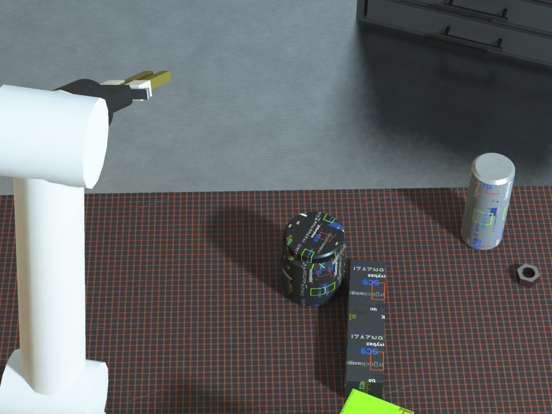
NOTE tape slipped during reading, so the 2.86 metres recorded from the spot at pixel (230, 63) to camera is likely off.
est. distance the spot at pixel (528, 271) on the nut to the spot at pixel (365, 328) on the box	0.24 metres
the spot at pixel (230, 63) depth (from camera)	2.99 metres
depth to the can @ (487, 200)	1.73 metres
